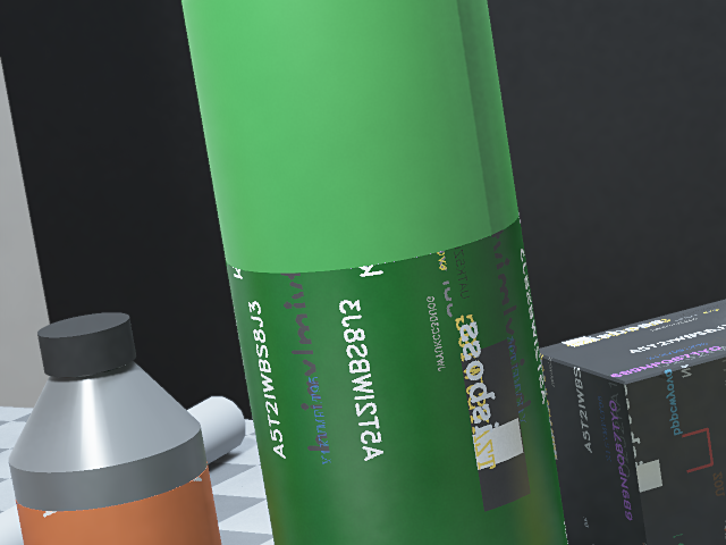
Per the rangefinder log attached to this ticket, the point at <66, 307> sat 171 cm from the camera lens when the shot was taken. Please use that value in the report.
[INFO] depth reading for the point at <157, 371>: 168 cm
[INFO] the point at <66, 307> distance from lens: 171 cm
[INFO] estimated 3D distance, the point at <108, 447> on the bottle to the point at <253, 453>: 34 cm
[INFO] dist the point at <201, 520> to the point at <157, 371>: 79 cm
